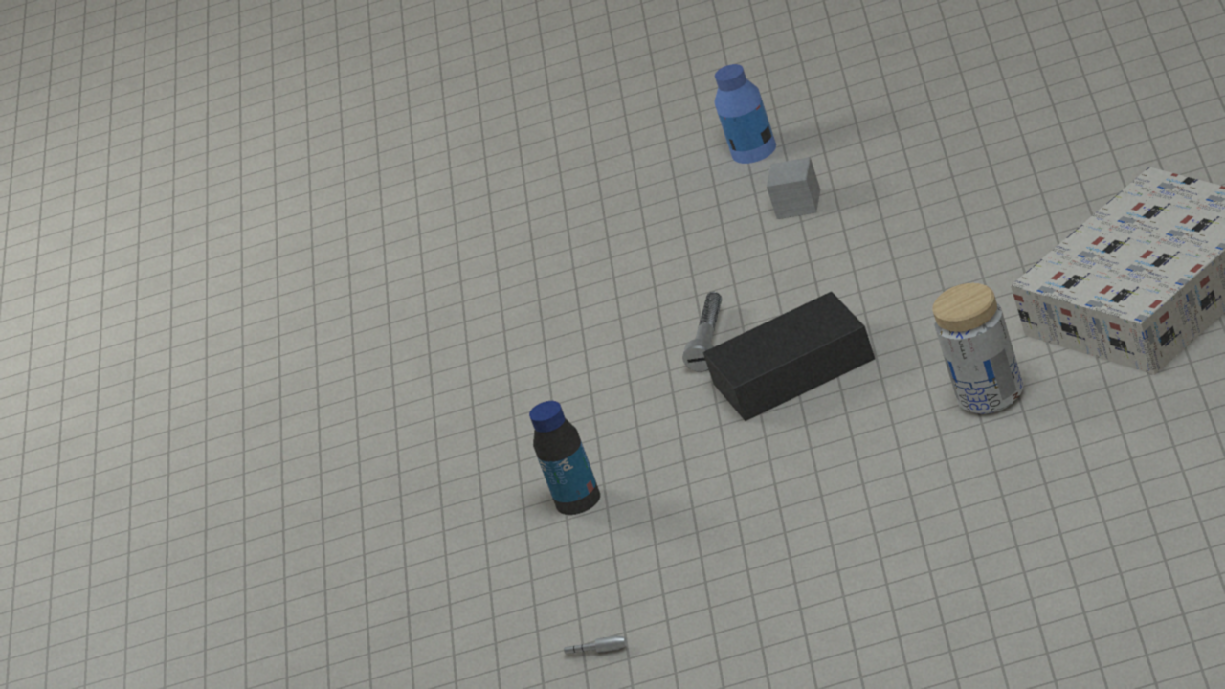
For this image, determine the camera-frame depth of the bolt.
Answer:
3.94 m
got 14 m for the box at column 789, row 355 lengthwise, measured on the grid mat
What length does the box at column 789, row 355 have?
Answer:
14 m can't be right. It looks like about 0.15 m.
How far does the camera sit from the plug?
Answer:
3.6 m
